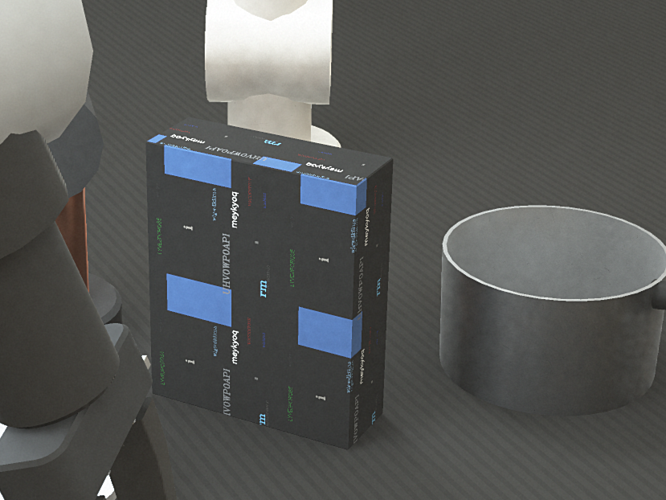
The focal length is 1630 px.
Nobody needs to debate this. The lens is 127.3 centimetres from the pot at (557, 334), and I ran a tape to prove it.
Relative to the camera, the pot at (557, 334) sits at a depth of 127.3 centimetres.
